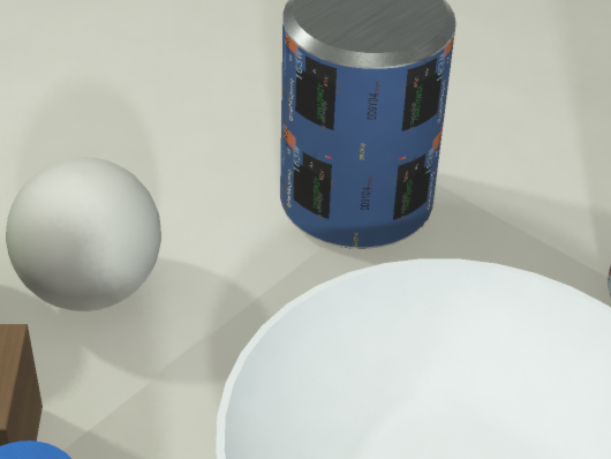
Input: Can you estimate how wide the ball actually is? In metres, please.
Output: 0.065
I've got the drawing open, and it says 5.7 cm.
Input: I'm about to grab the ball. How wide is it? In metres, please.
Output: 0.057
